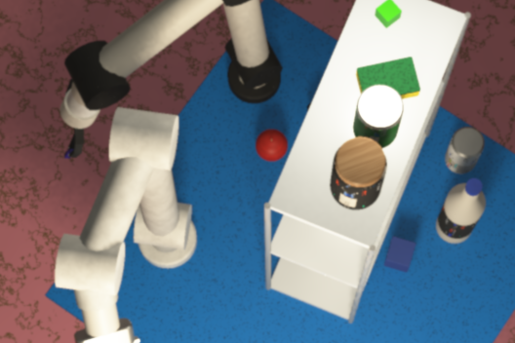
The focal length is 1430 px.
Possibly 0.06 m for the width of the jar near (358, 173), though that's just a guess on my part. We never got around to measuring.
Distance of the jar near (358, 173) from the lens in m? 2.16
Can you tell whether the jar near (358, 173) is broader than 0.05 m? Yes.
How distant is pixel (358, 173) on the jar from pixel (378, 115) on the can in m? 0.11
